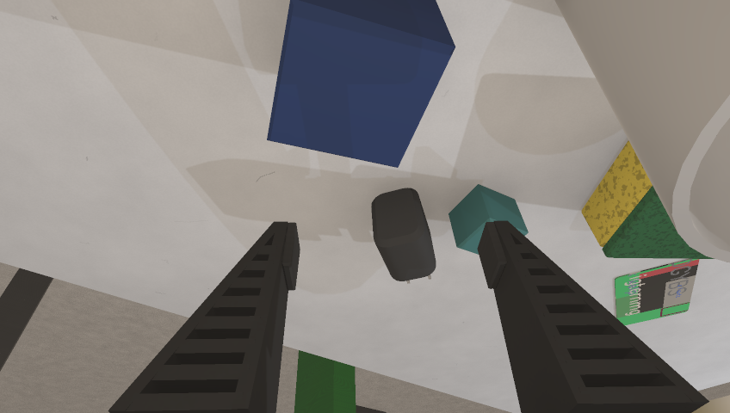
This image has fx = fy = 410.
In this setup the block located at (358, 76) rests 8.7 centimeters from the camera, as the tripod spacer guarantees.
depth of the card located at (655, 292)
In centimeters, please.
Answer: 22.5
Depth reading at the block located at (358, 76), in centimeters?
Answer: 8.7
